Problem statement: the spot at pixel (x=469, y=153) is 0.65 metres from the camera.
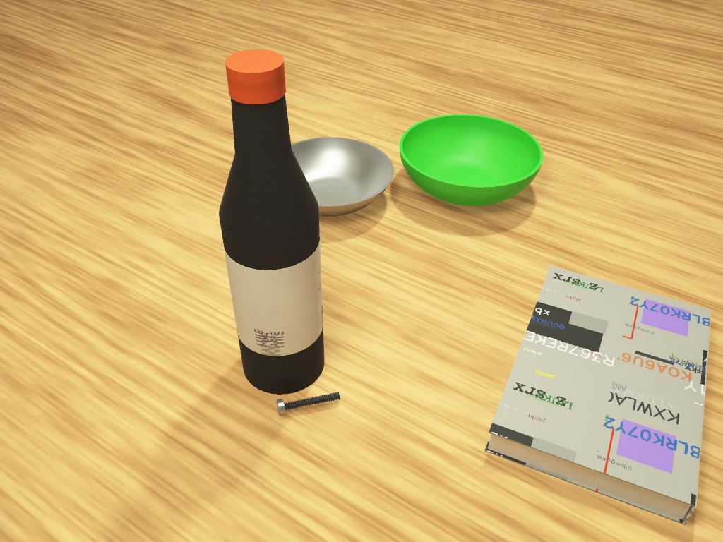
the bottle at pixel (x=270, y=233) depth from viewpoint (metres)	0.351
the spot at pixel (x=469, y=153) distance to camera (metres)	0.65
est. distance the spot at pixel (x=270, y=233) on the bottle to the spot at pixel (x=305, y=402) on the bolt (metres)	0.125
